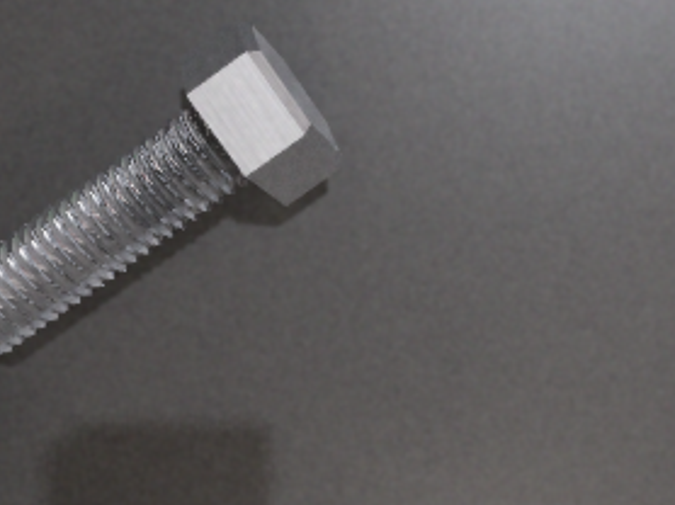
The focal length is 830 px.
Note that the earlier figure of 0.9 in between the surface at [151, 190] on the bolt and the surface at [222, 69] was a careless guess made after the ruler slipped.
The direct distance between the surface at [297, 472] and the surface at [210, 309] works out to 1.8 in.
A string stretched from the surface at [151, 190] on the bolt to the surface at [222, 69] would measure 1.2 in.
